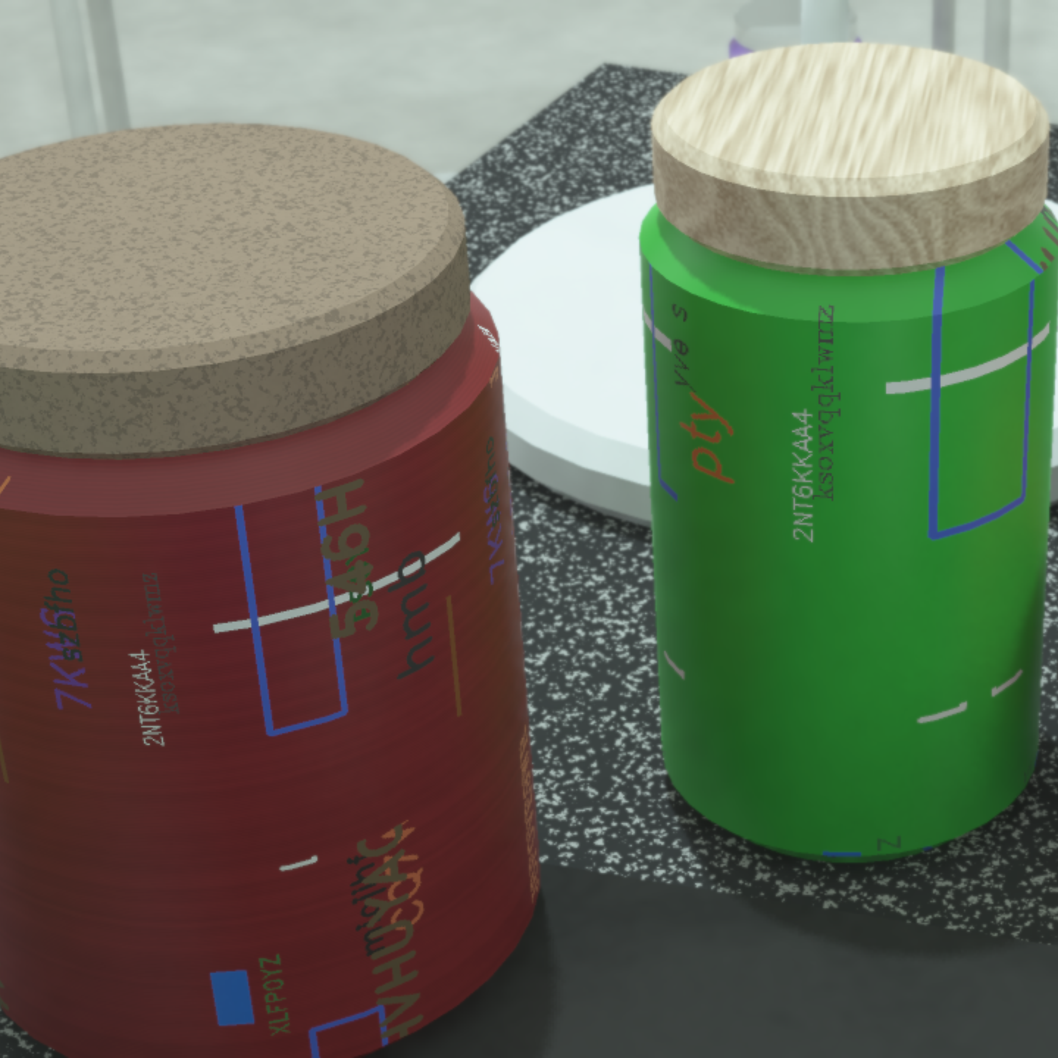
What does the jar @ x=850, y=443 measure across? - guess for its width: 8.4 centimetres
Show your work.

Depth ≈ 39.1 cm
Opposite edges: (648, 452), (1051, 452)
Size in the image = 1051 - 648 = 403 px
Focal length ≈ 2530 px
Actual size = depth × size in the image / focal length = 39.1 × 403 / 2530 = 6.2 cm
